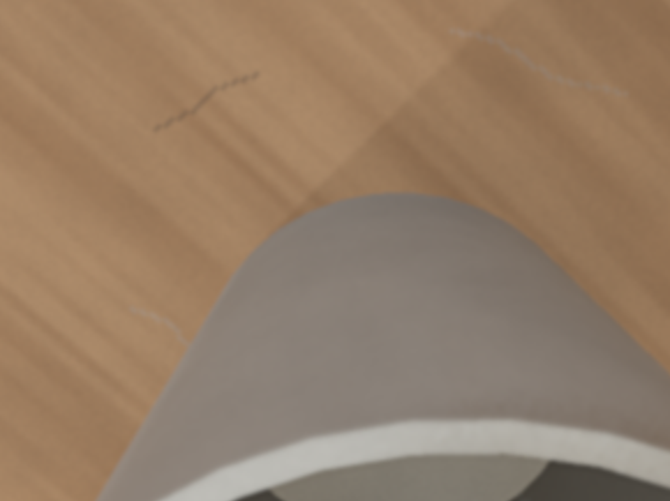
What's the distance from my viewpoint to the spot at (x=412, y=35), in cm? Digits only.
17.5
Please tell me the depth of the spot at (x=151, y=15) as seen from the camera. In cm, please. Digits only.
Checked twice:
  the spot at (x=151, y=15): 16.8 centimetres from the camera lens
16.8
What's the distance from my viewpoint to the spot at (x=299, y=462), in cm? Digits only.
9.3
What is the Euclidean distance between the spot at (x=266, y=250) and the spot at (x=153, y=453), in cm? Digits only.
6.4
